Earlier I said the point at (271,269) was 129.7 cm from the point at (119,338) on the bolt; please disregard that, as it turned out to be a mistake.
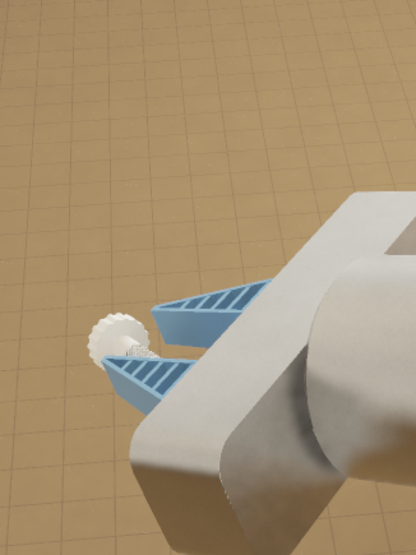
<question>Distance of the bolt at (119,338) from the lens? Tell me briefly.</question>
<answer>It's 45.6 cm away.</answer>
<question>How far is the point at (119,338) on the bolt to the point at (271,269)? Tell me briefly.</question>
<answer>I get 133.8 cm.</answer>
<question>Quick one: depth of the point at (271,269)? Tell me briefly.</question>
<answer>Close to 178.9 cm.</answer>
